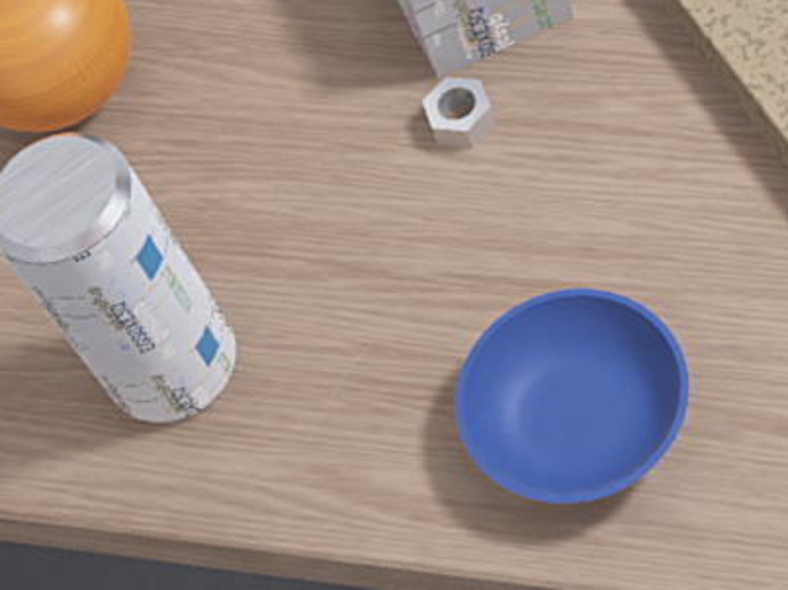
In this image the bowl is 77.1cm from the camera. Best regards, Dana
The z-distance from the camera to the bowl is 77.1cm.
